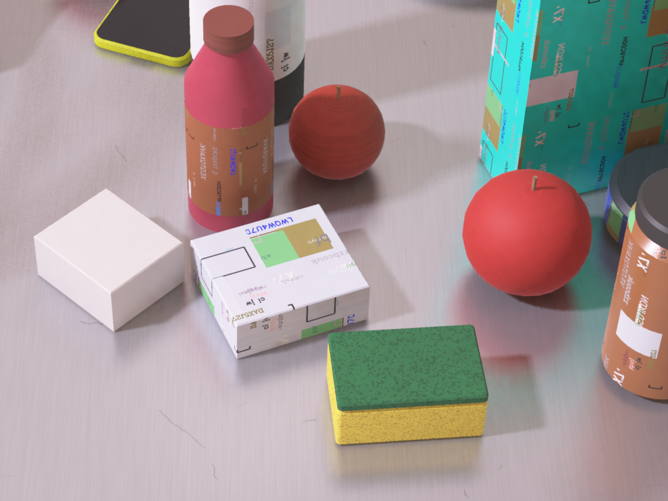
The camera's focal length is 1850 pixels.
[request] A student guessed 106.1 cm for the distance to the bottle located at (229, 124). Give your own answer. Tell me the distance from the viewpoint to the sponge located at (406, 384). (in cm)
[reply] 103.8 cm
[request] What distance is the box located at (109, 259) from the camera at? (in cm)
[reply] 110.2 cm
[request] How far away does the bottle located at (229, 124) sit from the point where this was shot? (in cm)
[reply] 110.3 cm
